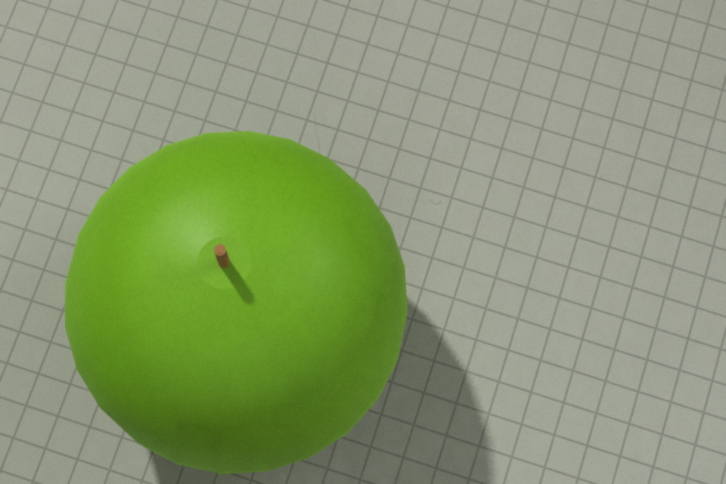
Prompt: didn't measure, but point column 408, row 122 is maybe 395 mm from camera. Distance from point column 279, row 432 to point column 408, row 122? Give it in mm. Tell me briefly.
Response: About 111 mm, straight-line.

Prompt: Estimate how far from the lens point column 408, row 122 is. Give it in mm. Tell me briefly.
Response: 398 mm or so.

